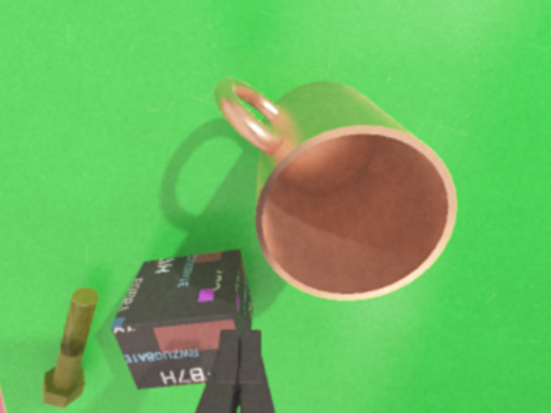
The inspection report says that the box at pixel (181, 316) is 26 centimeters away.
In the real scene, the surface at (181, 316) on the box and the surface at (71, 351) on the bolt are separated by 16 centimeters, point to point.
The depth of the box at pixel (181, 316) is 26 centimeters.
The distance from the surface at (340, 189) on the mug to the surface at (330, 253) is 8 centimeters.
